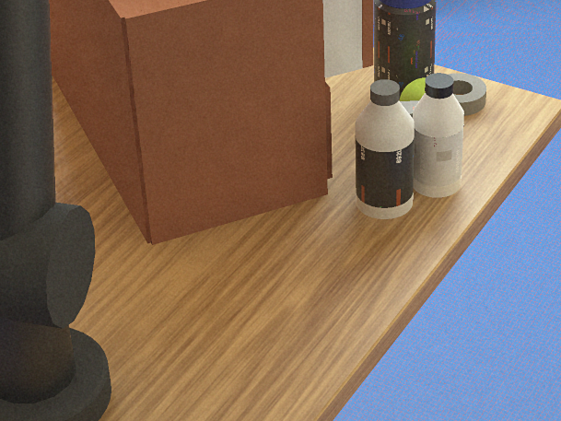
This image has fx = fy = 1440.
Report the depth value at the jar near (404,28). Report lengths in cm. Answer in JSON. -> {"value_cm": 163.4}
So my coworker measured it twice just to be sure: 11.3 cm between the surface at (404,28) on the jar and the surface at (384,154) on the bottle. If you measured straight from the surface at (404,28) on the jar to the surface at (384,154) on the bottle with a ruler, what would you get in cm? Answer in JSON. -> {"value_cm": 11.3}
